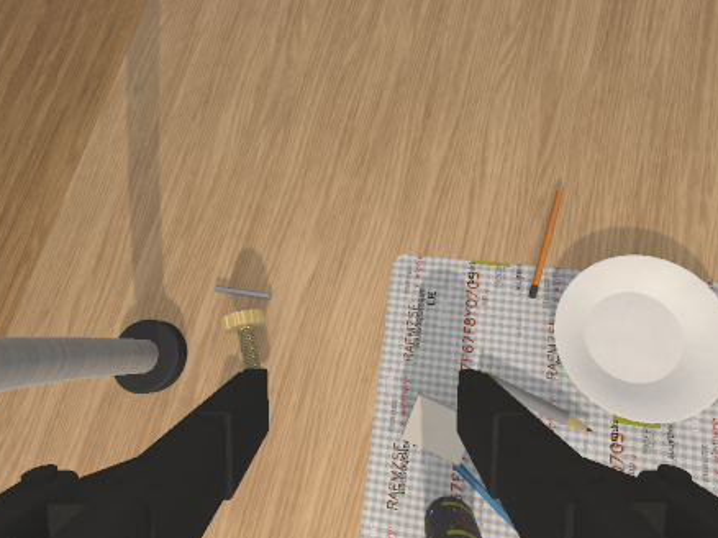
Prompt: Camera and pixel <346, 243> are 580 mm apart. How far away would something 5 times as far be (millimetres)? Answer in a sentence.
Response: Going by the figure you gave, it's 2900 mm.

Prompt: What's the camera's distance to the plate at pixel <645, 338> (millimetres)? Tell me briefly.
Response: 475 mm from the camera.

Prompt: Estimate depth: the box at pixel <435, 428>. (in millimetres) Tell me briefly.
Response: 454 mm.

